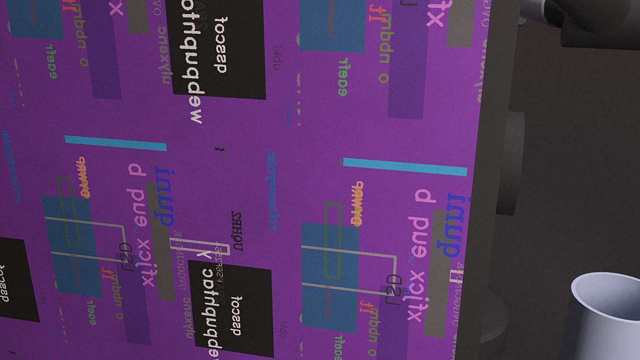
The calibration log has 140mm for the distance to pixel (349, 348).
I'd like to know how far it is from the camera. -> 140mm
